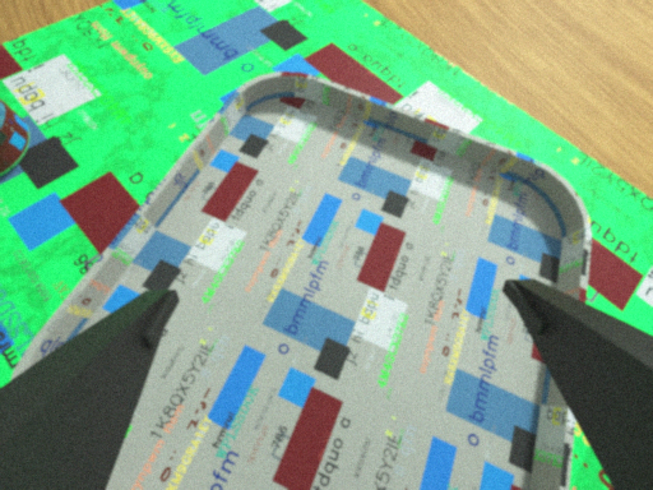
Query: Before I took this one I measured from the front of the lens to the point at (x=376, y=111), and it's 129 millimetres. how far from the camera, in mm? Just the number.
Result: 129
